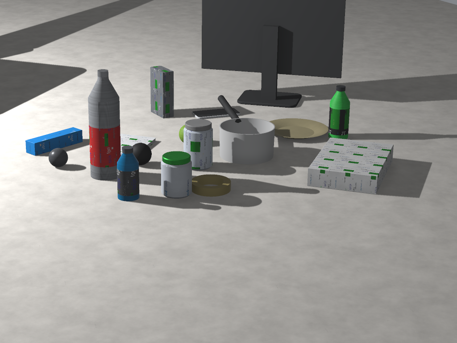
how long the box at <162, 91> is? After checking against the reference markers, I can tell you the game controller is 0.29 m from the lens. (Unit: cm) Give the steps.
Depth ≈ 332.9 cm
Edge pixels: (161, 66), (162, 117)
Size in the image = √((162 − 161)² + (117 − 66)²) = 51 px
Focal length ≈ 970 px
Physical size = depth × size in the image / focal length = 332.9 × 51 / 970 = 17.5 cm
